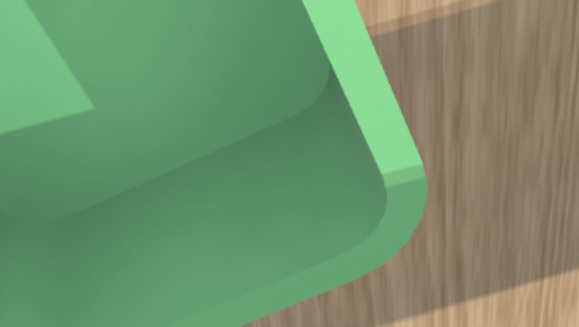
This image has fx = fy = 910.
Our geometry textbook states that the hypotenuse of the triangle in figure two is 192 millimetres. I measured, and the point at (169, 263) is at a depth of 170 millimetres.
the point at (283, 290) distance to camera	157 millimetres
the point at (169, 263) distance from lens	170 millimetres
